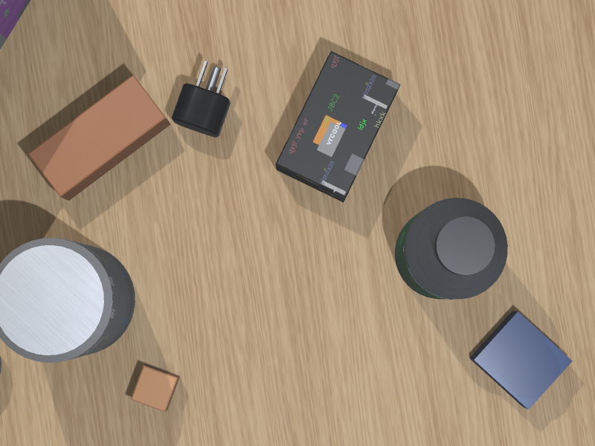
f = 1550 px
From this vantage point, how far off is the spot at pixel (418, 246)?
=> About 0.828 m
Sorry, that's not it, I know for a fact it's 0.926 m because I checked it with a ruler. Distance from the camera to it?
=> 0.926 m
